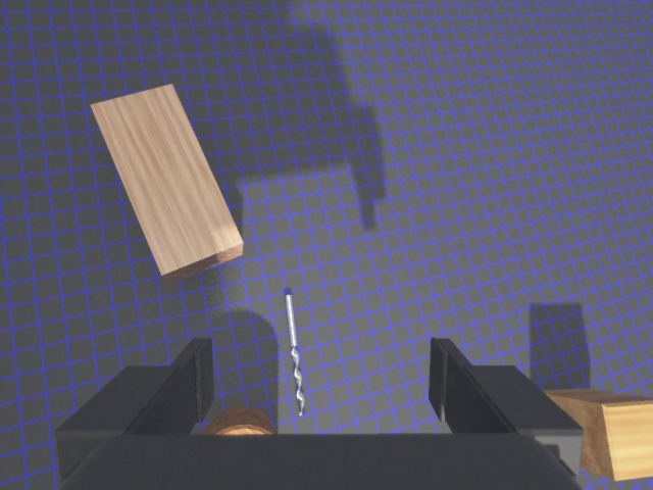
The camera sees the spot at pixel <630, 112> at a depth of 30.5 cm.
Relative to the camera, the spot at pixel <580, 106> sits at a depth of 29.4 cm.
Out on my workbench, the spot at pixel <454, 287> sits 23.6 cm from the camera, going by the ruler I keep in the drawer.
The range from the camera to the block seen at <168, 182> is 18.2 cm.
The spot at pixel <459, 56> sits 27.8 cm from the camera.
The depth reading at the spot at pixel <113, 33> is 22.3 cm.
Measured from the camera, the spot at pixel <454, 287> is 23.6 cm away.
